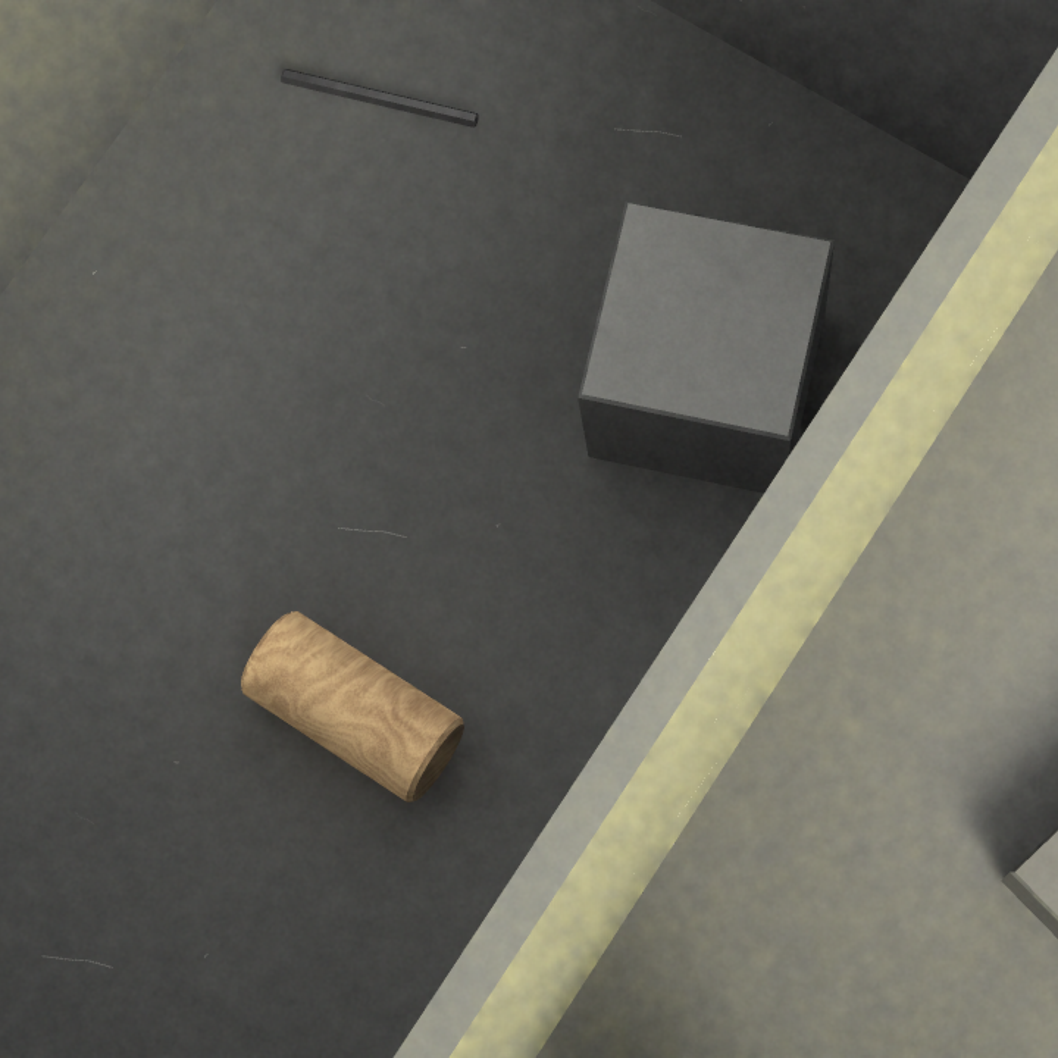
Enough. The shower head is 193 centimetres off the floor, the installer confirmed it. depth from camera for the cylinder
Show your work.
Real size ≈ 2.6 cm
Edge pixels: (324, 747), (378, 665)
Size in pixels = √((378 − 324)² + (747 − 665)²) = 98 px
Focal length ≈ 2410 px
Depth = focal length × real size ÷ size in pixels = 2410 × 2.6 ÷ 98 = 63.9 cm
